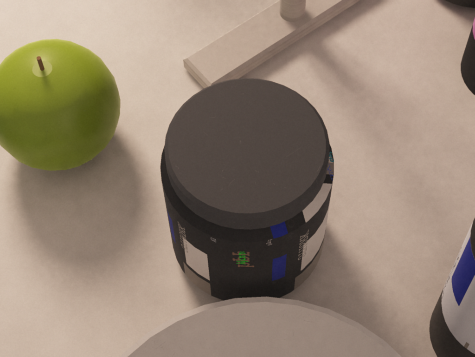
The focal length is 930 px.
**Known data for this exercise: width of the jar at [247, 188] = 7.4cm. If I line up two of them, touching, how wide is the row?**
14.8cm

